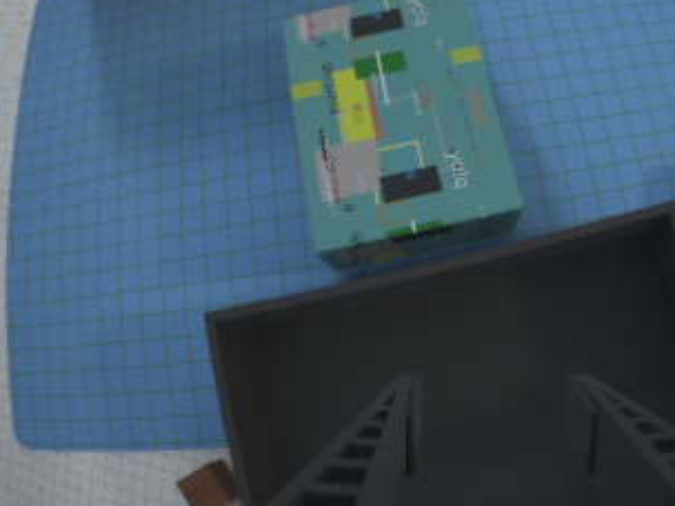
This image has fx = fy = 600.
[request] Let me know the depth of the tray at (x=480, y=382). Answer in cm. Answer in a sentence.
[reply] It's 31.2 centimetres away.
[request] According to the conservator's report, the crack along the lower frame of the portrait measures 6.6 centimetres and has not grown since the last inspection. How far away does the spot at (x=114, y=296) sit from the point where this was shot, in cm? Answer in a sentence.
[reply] I'd say 36.7 centimetres.
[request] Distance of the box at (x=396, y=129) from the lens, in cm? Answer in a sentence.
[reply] The camera is 29.5 centimetres from the box at (x=396, y=129).
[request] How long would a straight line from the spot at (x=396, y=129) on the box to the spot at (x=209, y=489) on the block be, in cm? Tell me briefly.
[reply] Looks like 21.6 centimetres.
